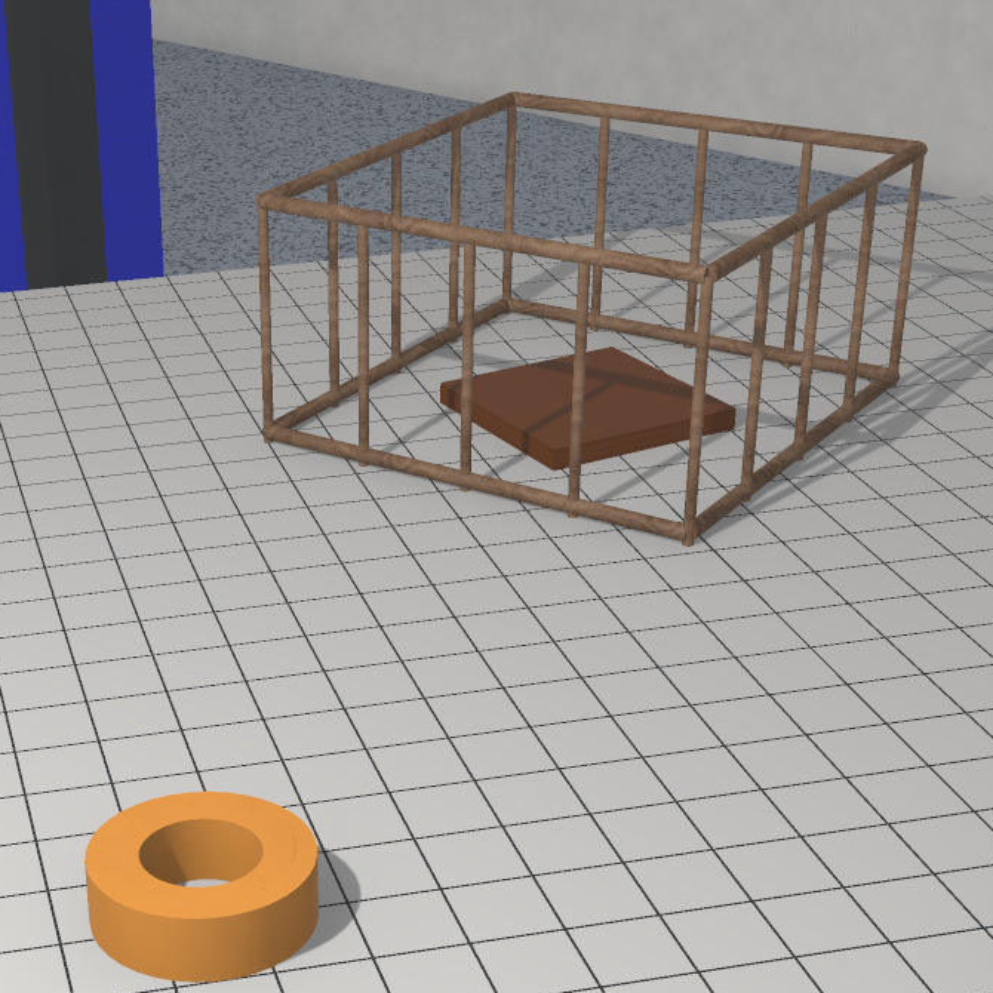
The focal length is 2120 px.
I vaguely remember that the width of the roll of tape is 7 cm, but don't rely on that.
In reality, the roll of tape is 6 cm wide.
